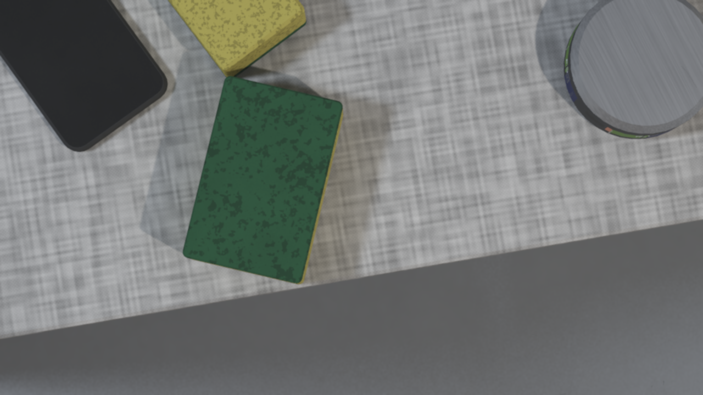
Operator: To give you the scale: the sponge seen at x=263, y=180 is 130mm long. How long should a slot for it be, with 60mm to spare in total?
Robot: 190mm.
